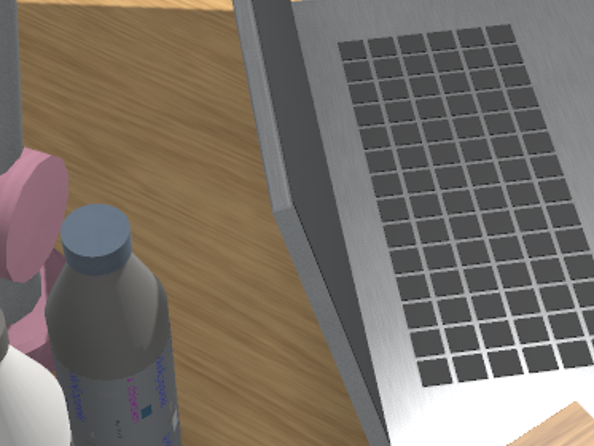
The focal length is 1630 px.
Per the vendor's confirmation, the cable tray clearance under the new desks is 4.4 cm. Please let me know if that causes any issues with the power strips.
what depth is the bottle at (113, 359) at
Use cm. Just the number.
72.6
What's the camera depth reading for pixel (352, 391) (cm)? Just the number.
76.2
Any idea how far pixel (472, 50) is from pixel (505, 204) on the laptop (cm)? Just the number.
12.8
